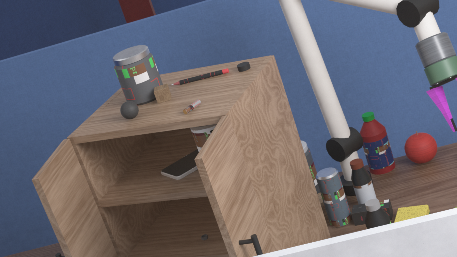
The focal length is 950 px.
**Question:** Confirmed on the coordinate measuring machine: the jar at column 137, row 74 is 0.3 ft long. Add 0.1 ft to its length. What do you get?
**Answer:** 0.4 ft

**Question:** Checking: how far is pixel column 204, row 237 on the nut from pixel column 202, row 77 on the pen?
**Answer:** 0.8 ft

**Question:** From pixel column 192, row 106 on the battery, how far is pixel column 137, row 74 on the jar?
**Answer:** 0.4 ft

